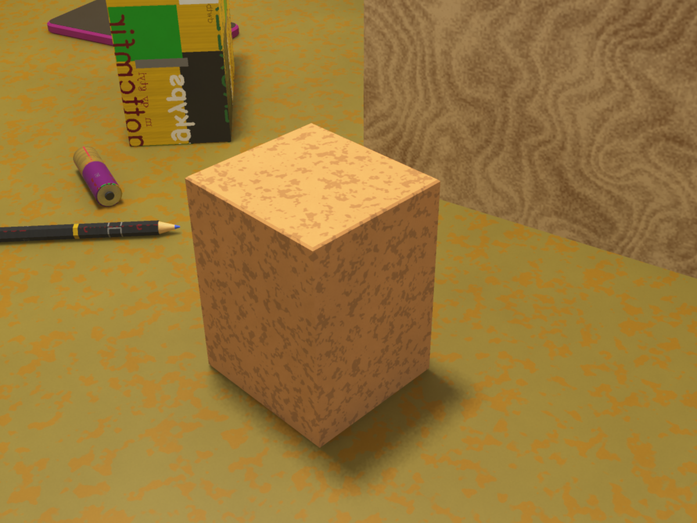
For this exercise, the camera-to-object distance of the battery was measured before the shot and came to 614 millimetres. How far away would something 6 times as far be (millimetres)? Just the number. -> 3684
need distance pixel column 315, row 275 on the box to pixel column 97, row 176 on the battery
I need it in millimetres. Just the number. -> 301
